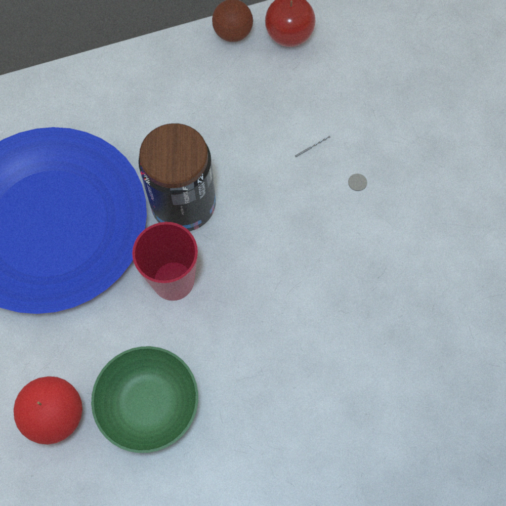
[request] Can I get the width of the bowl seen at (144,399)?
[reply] 0.122 metres
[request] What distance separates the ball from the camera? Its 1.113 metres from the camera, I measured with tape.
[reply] 1.113 metres
